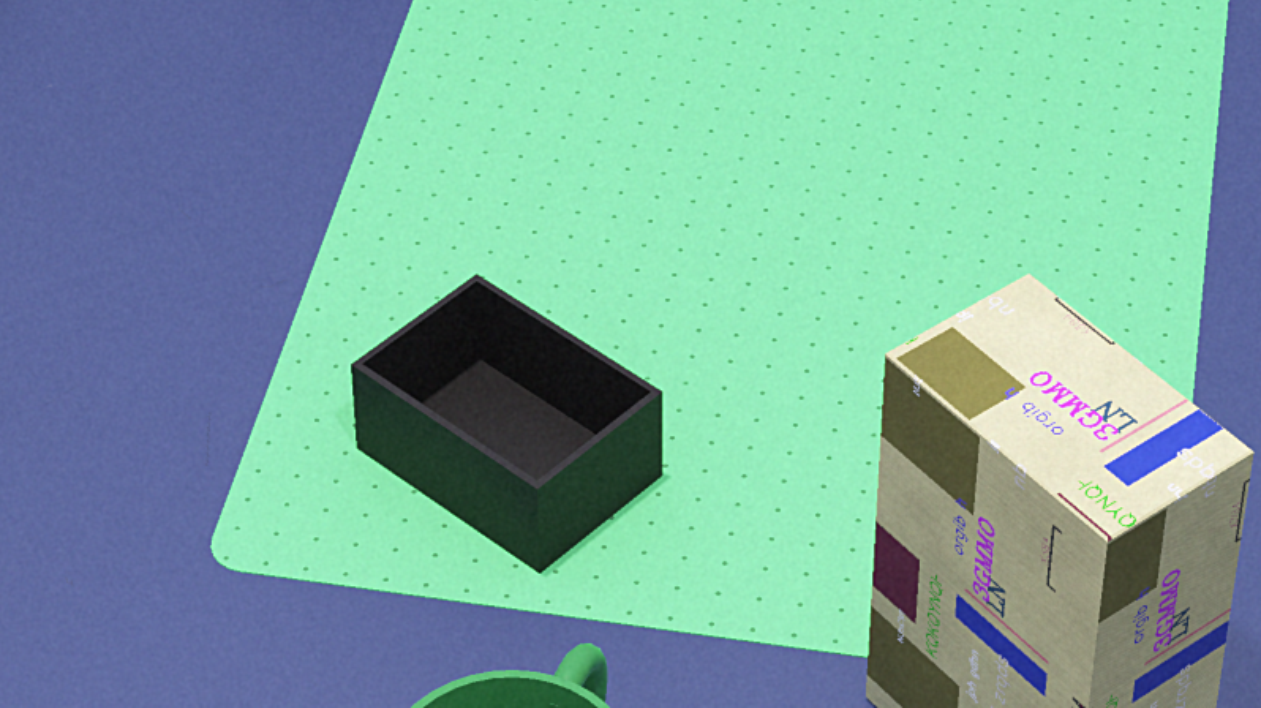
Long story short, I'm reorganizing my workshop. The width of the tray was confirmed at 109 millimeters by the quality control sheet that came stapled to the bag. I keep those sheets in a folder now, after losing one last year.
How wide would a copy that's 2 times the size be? That would be 218 millimeters.
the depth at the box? 1125 millimeters from the camera.
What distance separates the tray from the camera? It's 1373 millimeters away.
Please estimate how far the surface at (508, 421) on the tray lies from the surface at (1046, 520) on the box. Straight line: 304 millimeters.
